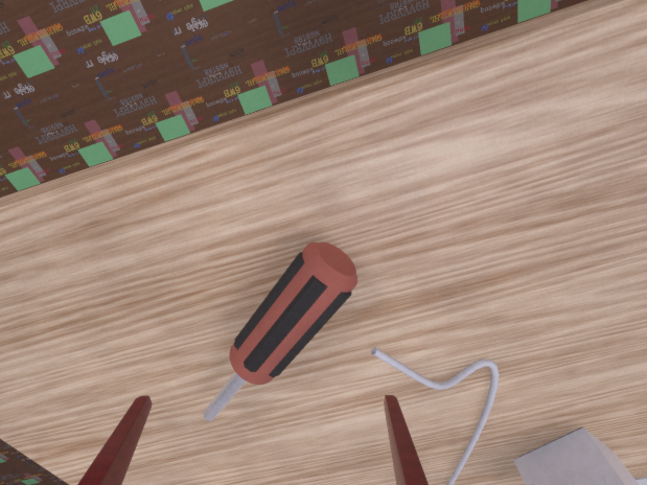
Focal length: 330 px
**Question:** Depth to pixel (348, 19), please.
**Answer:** 0.664 m.

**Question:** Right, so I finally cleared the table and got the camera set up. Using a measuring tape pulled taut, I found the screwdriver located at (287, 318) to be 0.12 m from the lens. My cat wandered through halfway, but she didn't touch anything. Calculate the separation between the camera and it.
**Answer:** 0.12 m.

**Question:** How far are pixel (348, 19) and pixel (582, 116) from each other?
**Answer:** 0.708 m.

